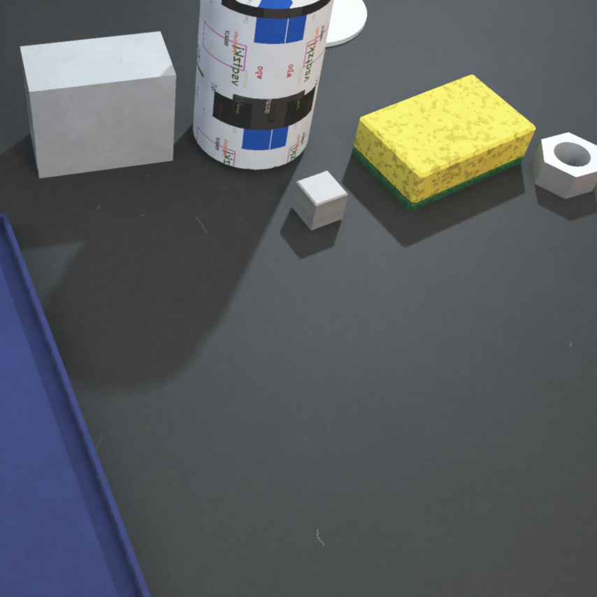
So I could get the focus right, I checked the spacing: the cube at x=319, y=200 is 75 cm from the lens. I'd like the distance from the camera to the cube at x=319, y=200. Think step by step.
Distance from the camera ≈ 75.0 cm (from the question)
There's nothing to calculate: the depth is 75.0 cm.
